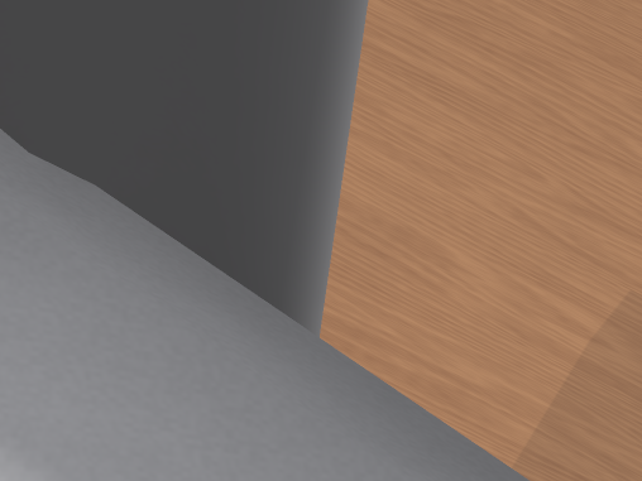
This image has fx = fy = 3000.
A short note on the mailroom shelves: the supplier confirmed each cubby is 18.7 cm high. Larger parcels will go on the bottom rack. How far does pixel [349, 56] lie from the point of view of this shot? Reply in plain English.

Somewhere near 31.7 cm.

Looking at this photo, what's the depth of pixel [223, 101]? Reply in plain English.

It's 28 cm away.

